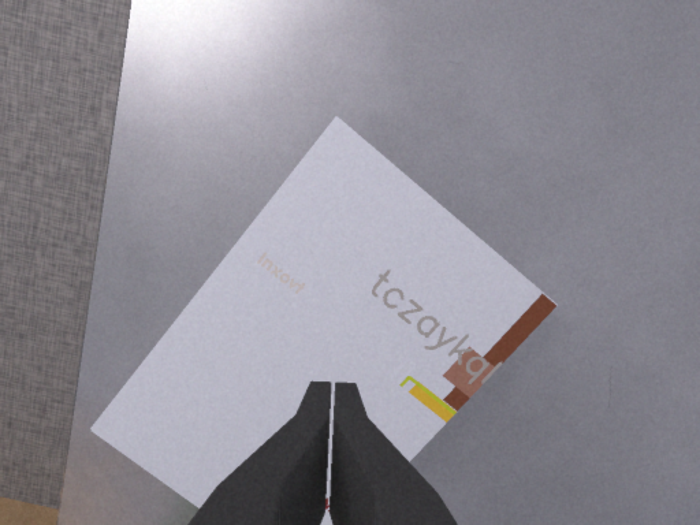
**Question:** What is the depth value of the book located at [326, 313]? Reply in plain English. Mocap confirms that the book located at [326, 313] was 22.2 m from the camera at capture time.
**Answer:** That 22.2 m doesn't fit this picture. I'd estimate 22.2 cm.

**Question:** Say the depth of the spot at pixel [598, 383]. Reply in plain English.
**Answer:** Estimated at 24.2 cm.

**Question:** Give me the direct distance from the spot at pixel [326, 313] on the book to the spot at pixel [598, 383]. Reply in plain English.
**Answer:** Looks like 15.1 cm.

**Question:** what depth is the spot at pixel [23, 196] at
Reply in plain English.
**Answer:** Roughly 101.7 cm.

